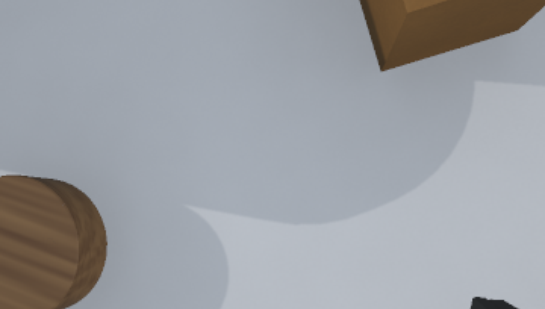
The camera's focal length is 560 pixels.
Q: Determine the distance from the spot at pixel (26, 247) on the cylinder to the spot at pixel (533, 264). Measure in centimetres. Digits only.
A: 12.5
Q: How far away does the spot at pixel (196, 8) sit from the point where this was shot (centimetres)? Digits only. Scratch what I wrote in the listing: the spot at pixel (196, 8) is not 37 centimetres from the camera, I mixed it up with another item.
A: 16.4
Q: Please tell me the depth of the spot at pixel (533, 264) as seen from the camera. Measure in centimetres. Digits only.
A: 15.2
